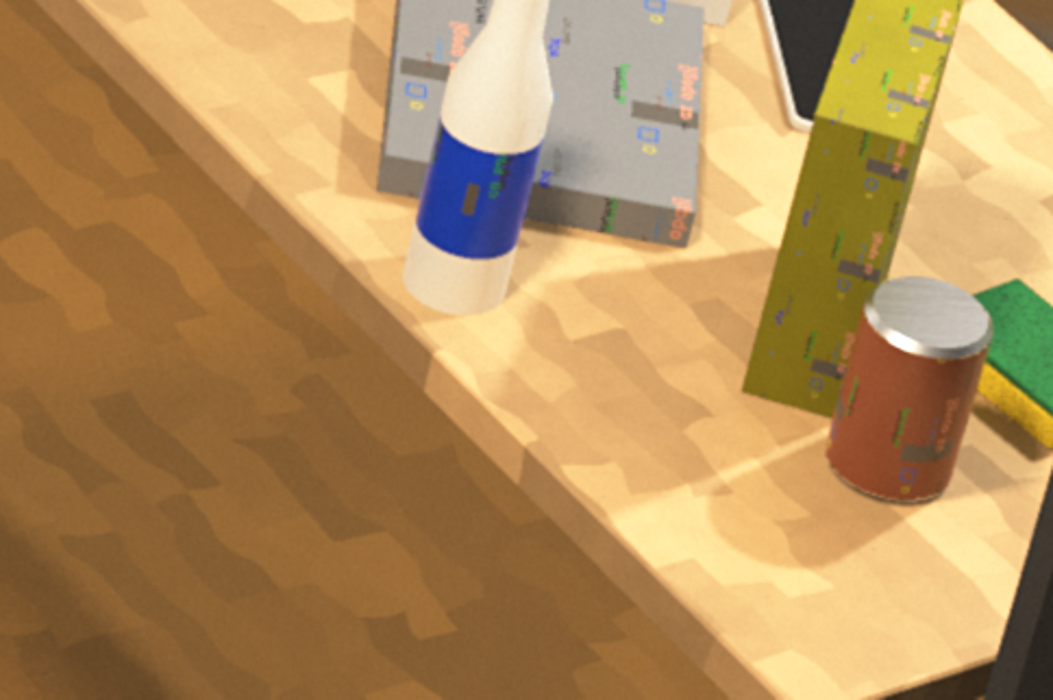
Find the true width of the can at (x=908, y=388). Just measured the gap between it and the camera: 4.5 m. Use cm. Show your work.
Depth = 450.0 cm, as given
Edges: (847, 372), (970, 406)
Size in pixels = √((970 − 847)² + (406 − 372)²) = 128 px
Focal length ≈ 7930 px
Real size = depth × size in pixels ÷ focal length = 450.0 × 128 ÷ 7930 = 7.3 cm
